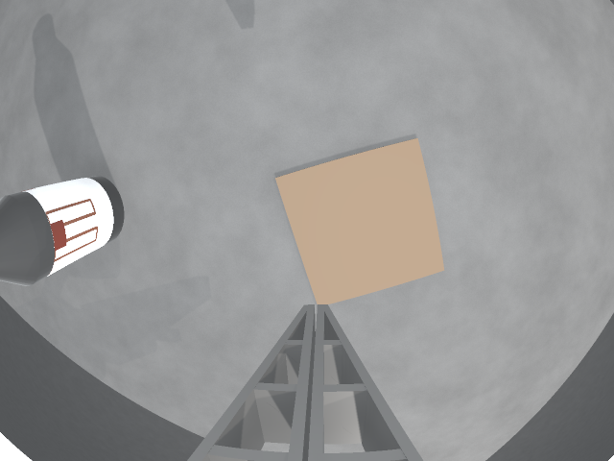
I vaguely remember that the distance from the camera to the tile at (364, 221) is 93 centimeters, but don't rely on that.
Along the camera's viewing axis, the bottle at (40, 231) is 13 centimeters out.
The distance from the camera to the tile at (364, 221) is 20 centimeters.
